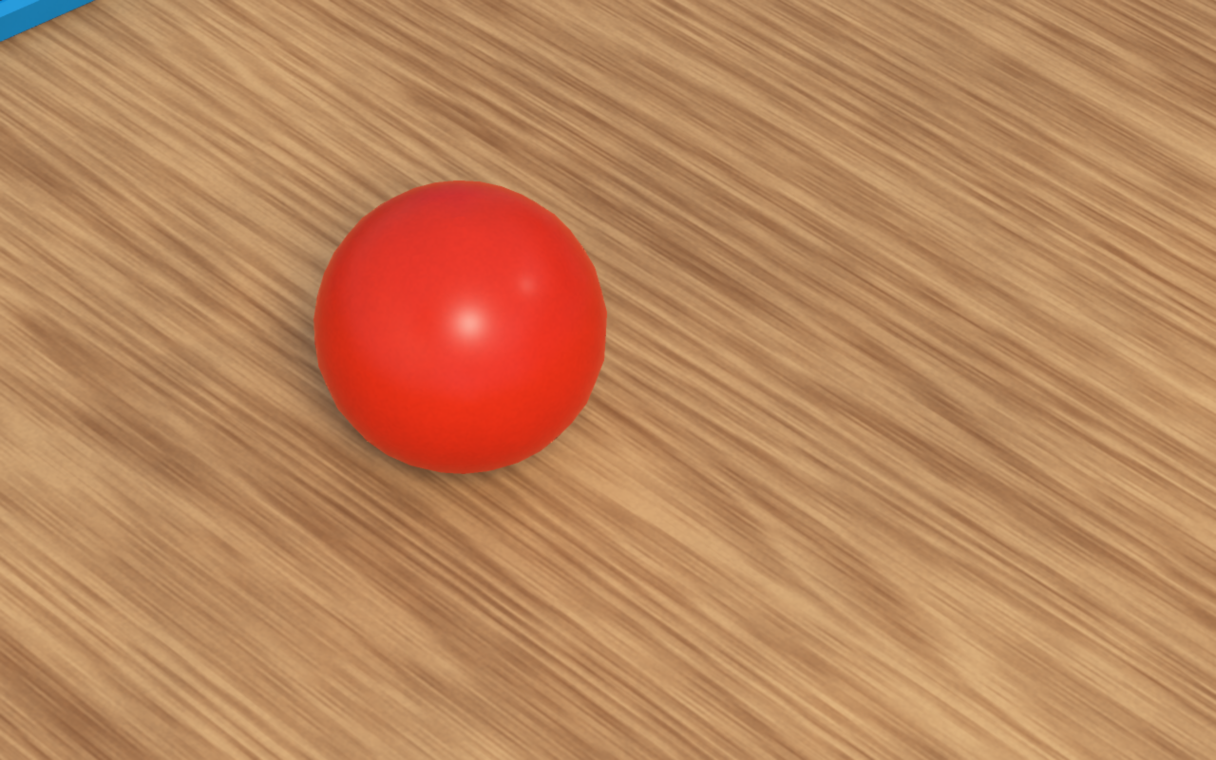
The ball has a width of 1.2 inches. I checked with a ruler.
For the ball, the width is 1.2 inches.
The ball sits 12 inches from the camera.
